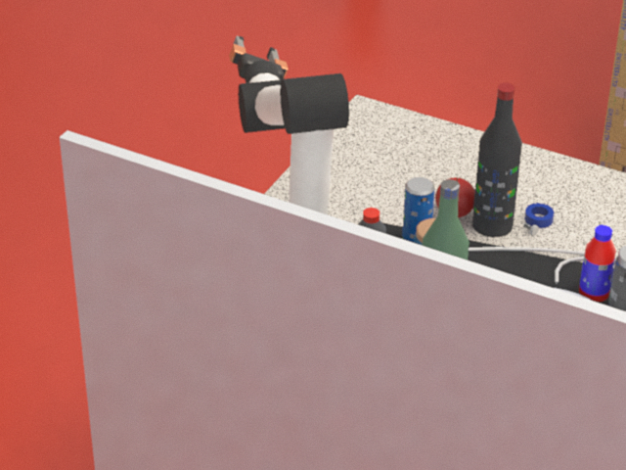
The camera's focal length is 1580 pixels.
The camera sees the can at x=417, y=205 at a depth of 9.2 feet.
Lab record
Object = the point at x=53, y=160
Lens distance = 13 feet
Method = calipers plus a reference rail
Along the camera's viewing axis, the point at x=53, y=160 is 13 feet out.
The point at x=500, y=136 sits 8.5 feet from the camera.
